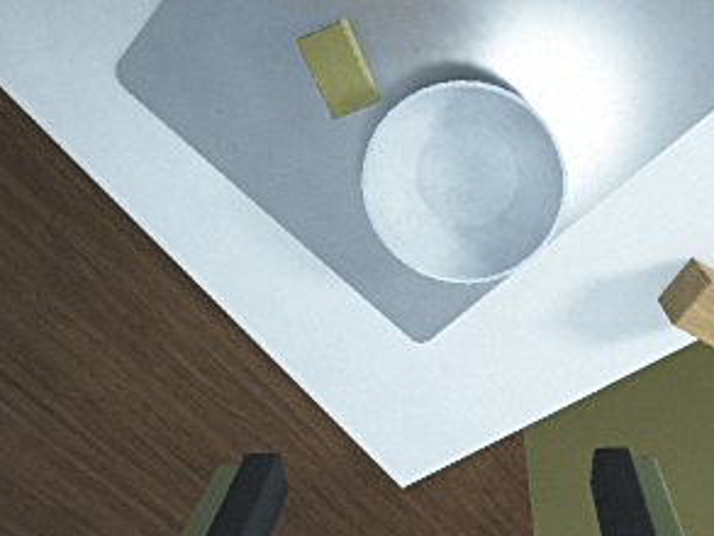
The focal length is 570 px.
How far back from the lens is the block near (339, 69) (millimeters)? Roughly 372 mm
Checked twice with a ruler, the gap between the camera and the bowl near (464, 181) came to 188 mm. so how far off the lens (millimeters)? 188 mm
